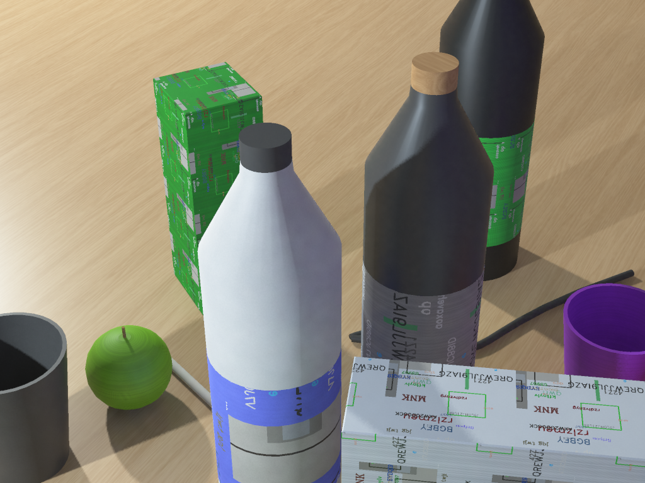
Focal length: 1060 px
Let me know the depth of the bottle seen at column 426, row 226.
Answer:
around 699 mm
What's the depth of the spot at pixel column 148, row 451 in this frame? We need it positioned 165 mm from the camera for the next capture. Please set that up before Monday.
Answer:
around 825 mm
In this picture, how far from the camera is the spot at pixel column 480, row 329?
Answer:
around 943 mm
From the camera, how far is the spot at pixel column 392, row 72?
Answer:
around 1364 mm
